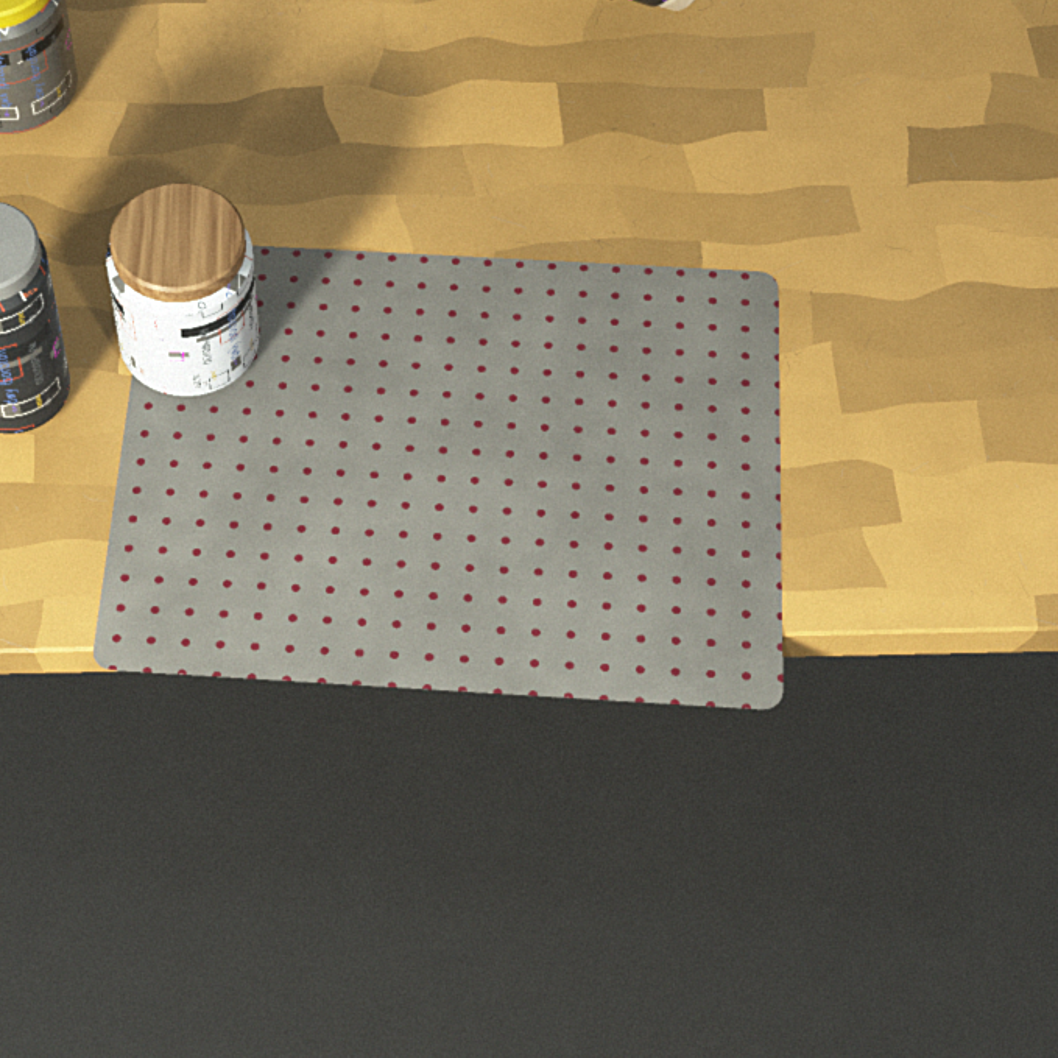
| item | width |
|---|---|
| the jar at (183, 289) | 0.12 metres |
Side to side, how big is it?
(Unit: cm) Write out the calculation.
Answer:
Real size = 12.0 cm (from the question)
Answer: 12.0 cm
